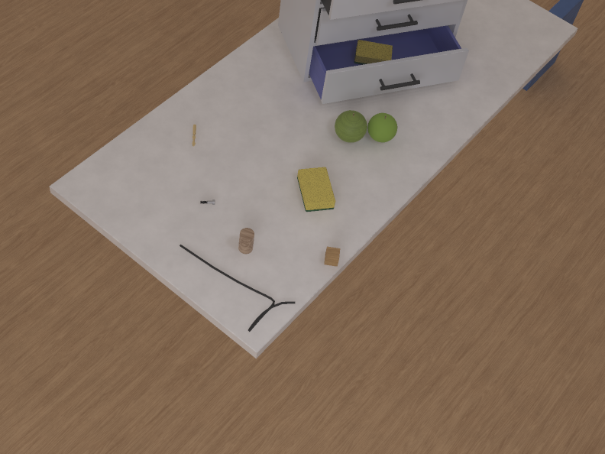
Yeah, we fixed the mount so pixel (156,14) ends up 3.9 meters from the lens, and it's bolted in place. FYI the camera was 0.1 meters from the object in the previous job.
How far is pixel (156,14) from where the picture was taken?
3.9 meters

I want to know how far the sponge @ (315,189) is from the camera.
2.19 meters

